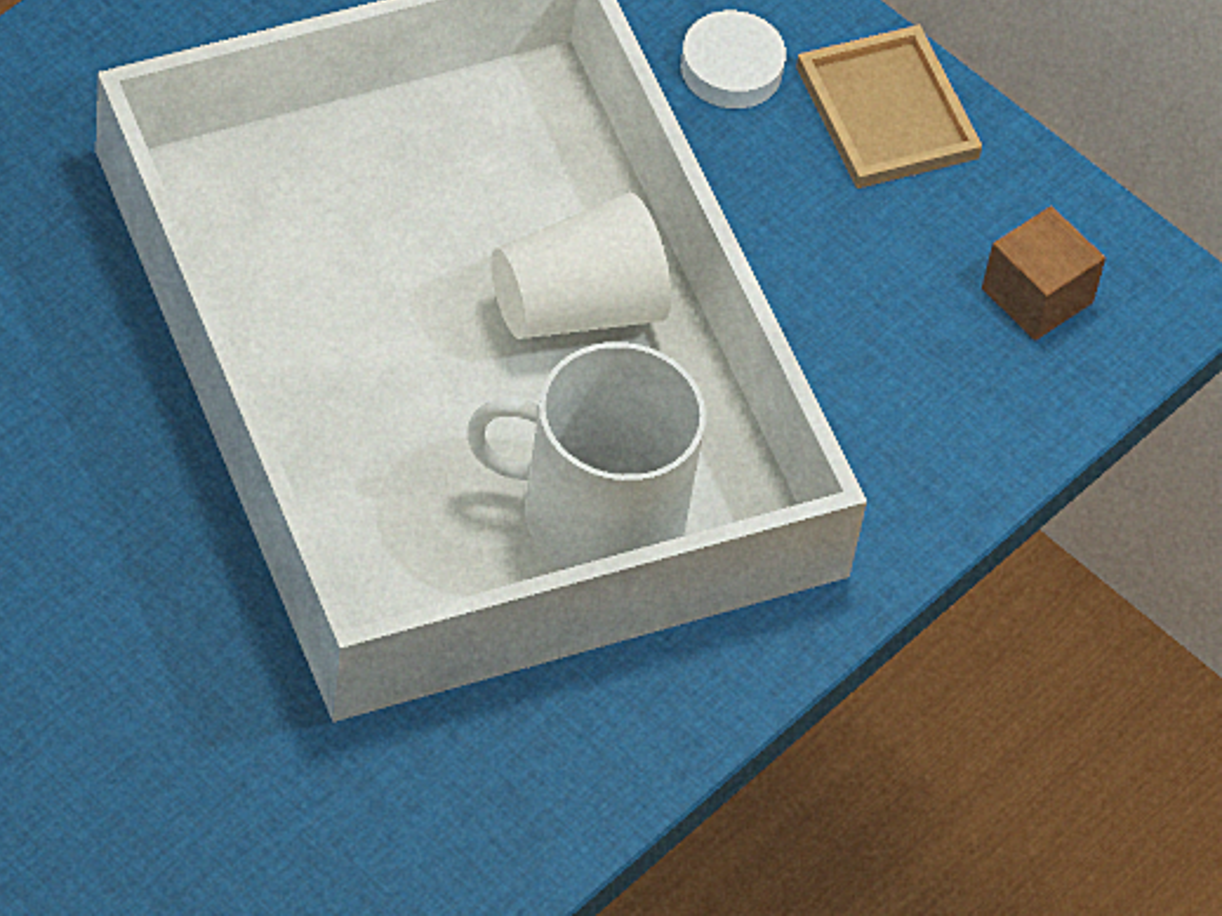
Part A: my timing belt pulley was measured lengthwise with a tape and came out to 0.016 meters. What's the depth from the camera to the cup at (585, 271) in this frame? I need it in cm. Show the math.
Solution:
Actual span ~ 9.4 cm
Opposite edges: (498, 293), (662, 252)
Span in the image = sqrt((662 - 498)**2 + (293 - 252)**2) = 169 px
Focal length ~ 5500 px
Distance from the camera = focal length * actual span / span in the image = 5500 * 9.4 / 169 = 305.9 cm
